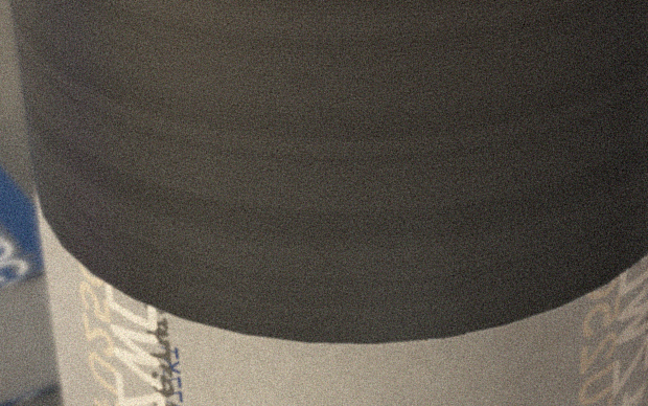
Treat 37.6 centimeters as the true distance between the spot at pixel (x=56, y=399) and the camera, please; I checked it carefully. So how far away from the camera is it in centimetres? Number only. 37.6
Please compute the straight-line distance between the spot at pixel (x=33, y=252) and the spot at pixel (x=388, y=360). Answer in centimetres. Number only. 20.4
